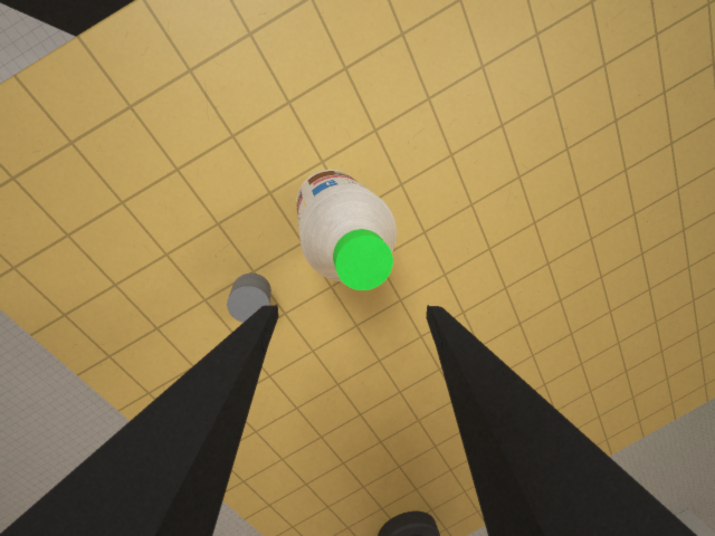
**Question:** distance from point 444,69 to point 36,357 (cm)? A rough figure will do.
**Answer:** ~161 cm.

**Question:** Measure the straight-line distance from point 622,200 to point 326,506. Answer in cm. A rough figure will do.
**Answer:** ~52 cm.

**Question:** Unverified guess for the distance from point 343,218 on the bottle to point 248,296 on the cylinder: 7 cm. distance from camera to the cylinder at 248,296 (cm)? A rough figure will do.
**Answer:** ~32 cm.

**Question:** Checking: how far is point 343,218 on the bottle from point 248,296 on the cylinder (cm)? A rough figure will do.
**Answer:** ~16 cm.

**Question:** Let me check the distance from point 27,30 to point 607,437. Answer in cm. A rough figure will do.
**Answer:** ~158 cm.

